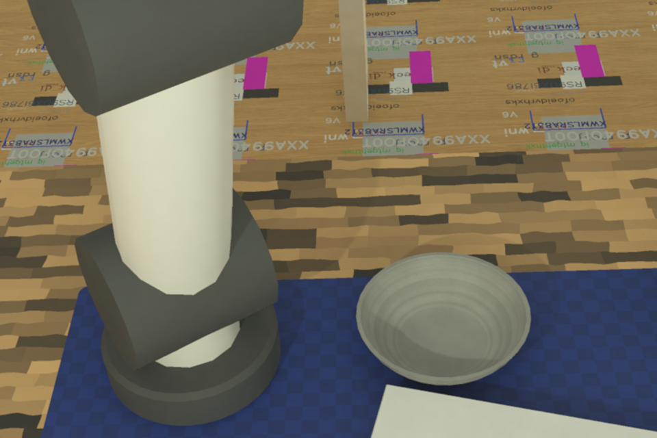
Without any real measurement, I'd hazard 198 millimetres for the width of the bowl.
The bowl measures 124 millimetres across.
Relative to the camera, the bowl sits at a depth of 807 millimetres.
